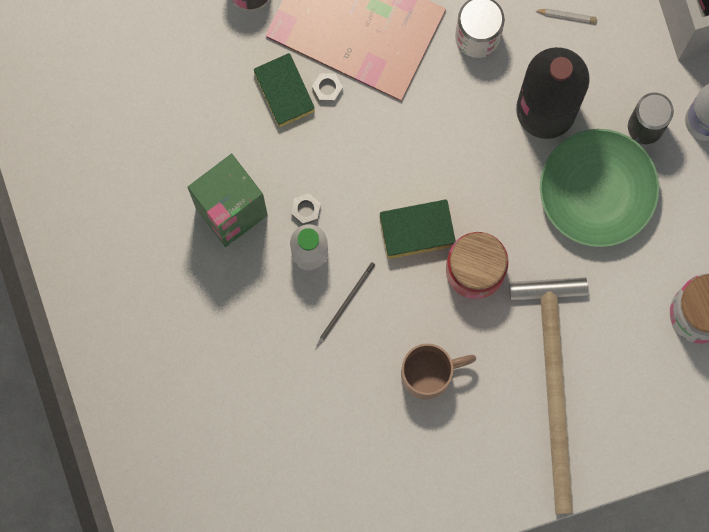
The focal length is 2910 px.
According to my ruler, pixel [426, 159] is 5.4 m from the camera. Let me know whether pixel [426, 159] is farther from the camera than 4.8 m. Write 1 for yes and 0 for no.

1

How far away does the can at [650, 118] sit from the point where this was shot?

5.2 m

